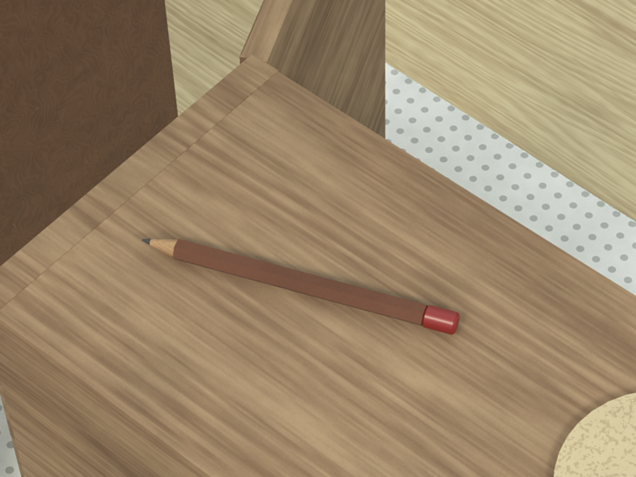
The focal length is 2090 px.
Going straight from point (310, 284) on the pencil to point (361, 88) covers 367 millimetres.
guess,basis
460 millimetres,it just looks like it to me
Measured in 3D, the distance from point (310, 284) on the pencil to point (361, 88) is 367 millimetres.
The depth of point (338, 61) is 1186 millimetres.
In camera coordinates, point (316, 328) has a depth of 917 millimetres.
